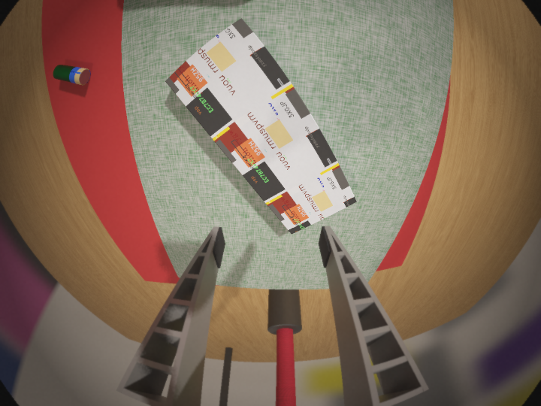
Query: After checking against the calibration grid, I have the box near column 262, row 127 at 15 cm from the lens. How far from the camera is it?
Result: 15 cm
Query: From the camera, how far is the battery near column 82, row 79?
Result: 11 cm
